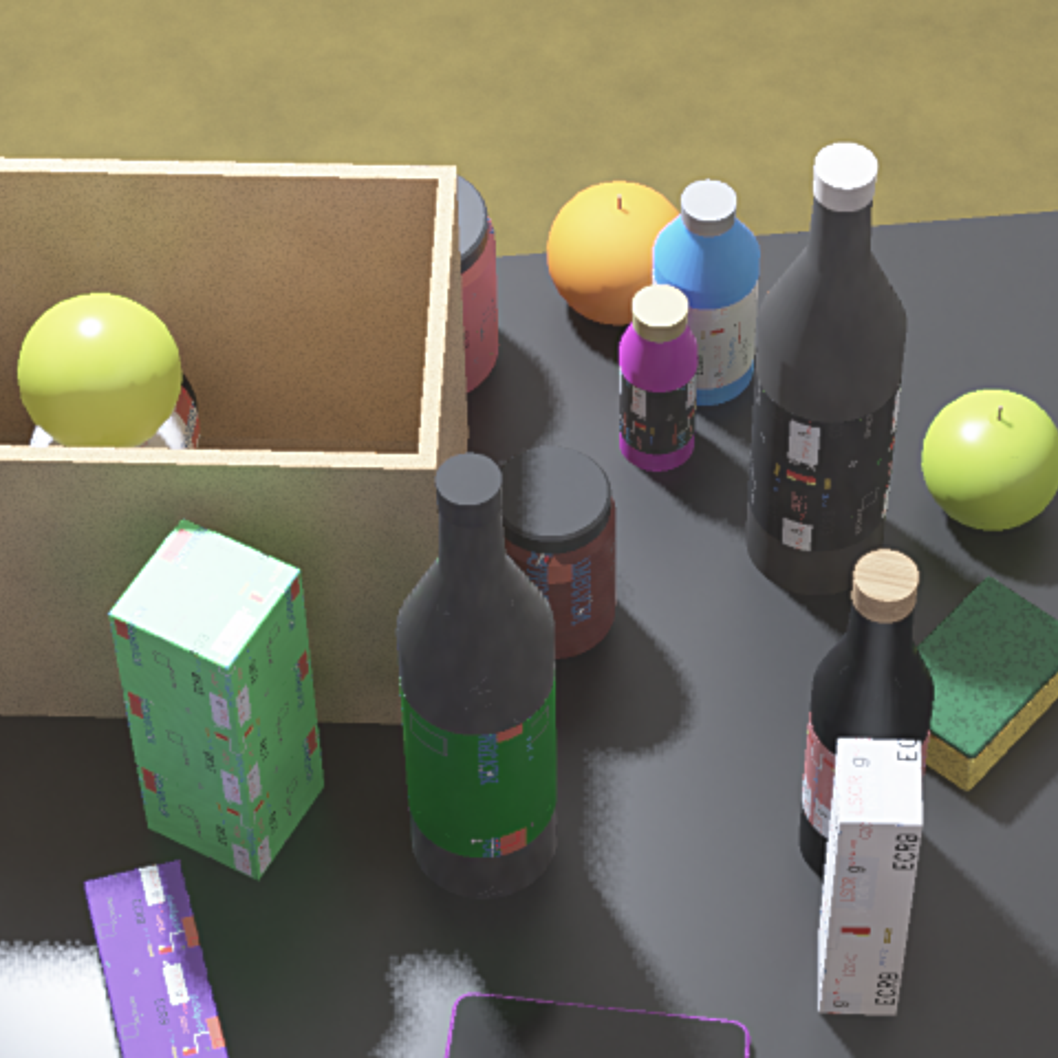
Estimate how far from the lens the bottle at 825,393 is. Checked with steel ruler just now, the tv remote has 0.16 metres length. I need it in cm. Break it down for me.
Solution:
Actual span: about 7.3 cm
Opposite edges: (757, 364), (900, 374)
Apparent span = sqrt((900 - 757)^2 + (374 - 364)^2) = 143 px
Focal length: about 3480 px
Distance from the camera = focal length * actual span / apparent span = 3480 * 7.3 / 143 = 177.7 cm
